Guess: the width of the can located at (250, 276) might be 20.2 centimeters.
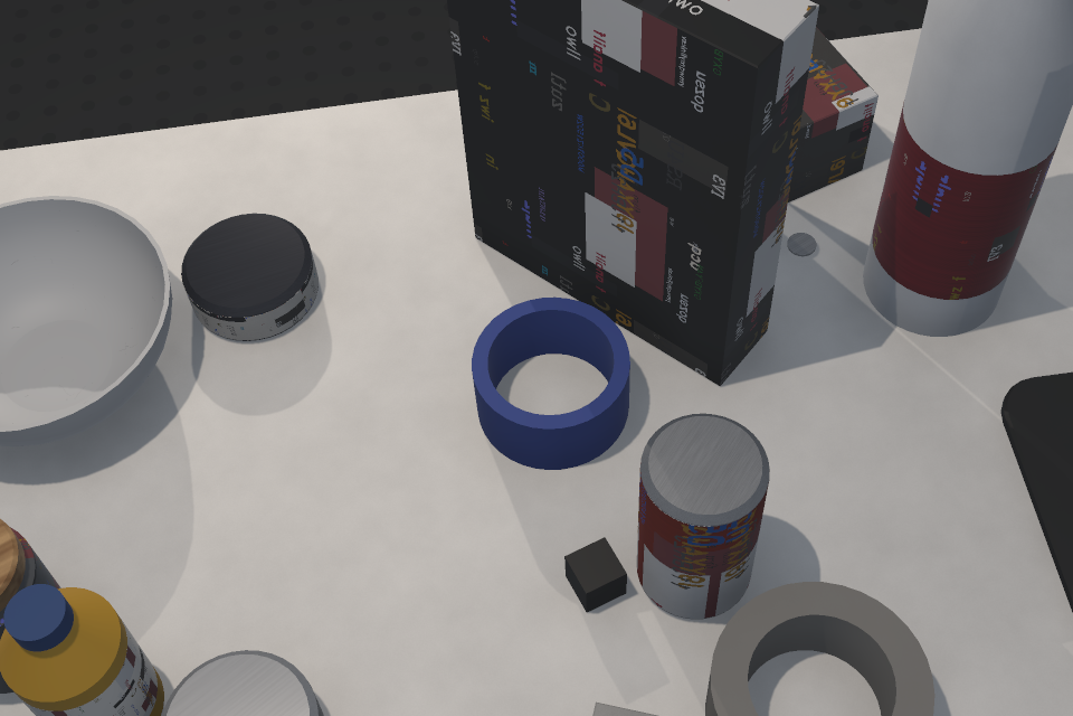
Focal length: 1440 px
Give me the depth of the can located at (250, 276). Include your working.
Actual span: about 8.3 cm
Edge pixels: (189, 300), (311, 254)
Span in pixels = sqrt((311 - 189)^2 + (300 - 254)^2) = 130 px
Distance from the camera = focal length * actual span / span in pixels = 1440 * 8.3 / 130 = 91.9 cm
